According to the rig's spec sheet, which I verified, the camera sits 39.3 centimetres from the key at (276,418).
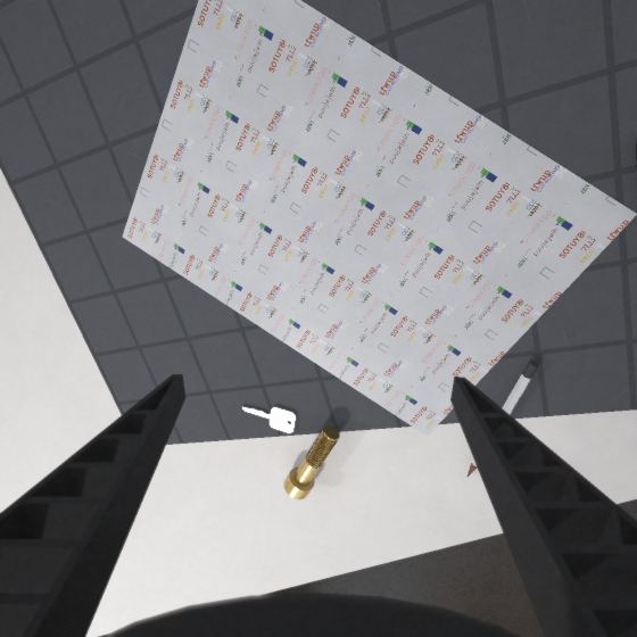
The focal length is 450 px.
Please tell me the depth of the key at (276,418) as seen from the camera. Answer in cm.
39.3 centimetres.
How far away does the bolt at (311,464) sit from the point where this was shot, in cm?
38.2 centimetres.
